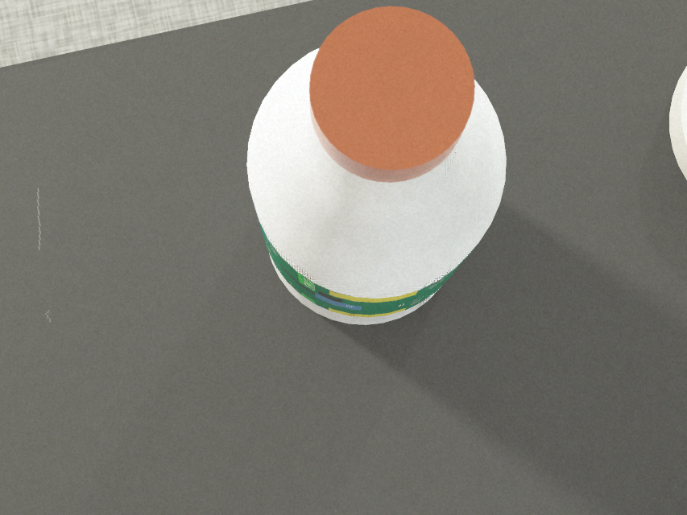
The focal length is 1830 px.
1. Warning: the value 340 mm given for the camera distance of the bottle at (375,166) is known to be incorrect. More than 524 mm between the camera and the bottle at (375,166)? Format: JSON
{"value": false}
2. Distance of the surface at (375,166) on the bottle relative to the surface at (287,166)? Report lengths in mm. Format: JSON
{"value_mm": 70}
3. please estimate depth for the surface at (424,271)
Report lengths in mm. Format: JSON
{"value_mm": 415}
